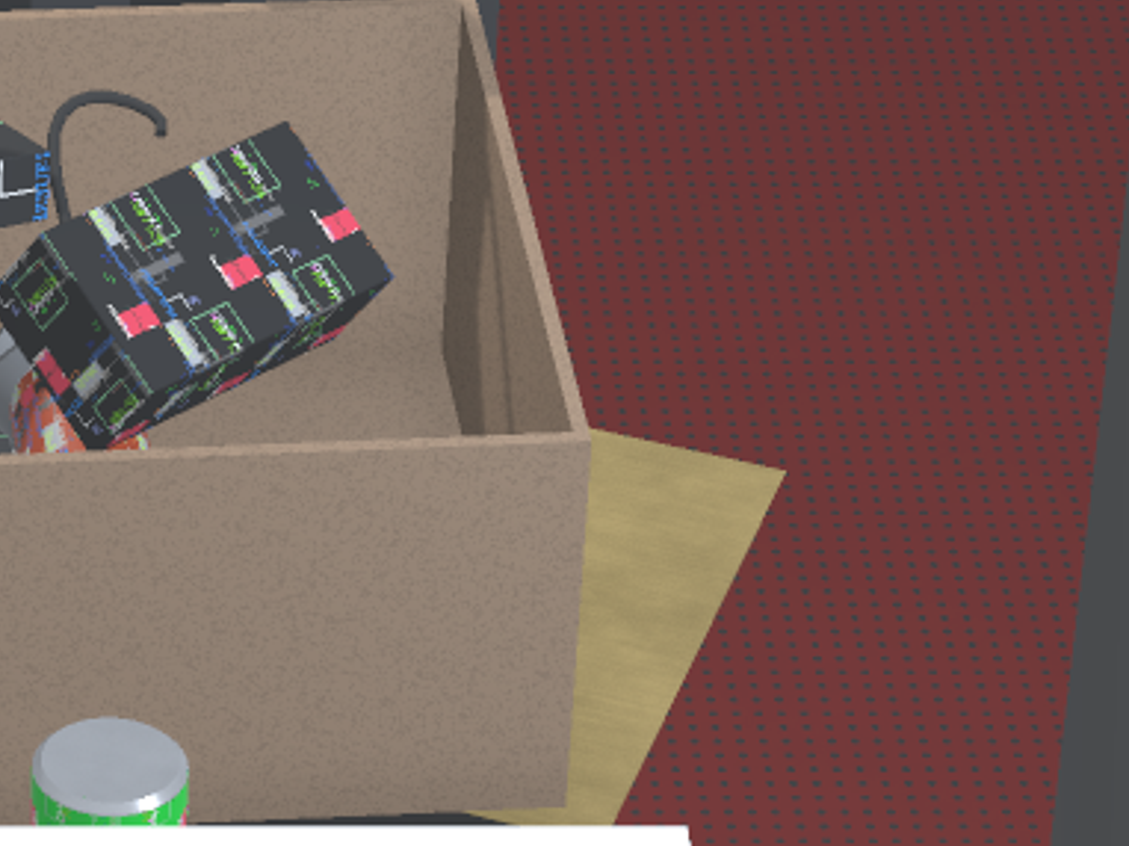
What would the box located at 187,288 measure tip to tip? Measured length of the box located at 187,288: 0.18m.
0.18m
